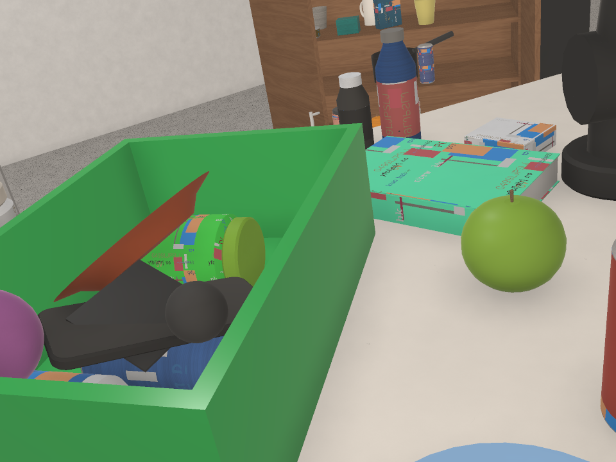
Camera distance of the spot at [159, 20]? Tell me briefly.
The spot at [159, 20] sits about 385.7 cm away.
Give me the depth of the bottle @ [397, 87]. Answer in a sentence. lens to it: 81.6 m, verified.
It looks closer to 81.6 cm, so I'd double-check that 81.6 m.
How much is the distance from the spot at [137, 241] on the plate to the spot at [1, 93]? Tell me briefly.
Just about 354.7 cm.
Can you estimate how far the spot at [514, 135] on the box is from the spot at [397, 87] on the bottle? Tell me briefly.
The distance is about 16 cm.
